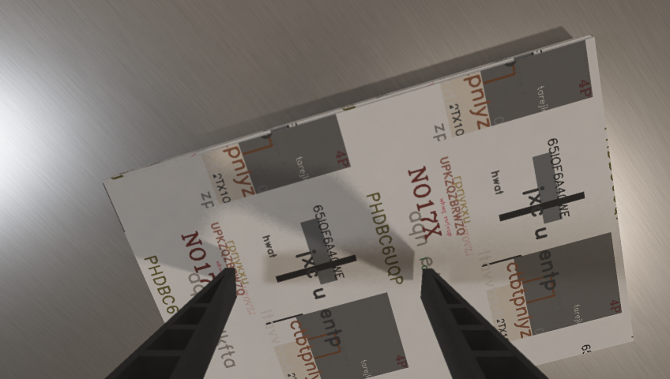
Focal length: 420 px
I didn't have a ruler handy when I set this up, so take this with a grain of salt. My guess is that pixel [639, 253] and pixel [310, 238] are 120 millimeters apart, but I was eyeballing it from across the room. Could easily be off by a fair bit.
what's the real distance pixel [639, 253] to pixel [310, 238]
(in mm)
138
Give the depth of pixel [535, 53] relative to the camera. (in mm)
143
